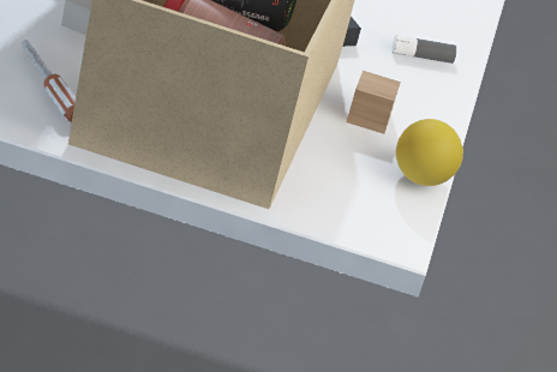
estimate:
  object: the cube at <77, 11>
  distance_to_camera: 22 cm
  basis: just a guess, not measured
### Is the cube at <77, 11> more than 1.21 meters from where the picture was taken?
Yes.

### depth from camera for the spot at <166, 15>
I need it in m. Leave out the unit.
1.5

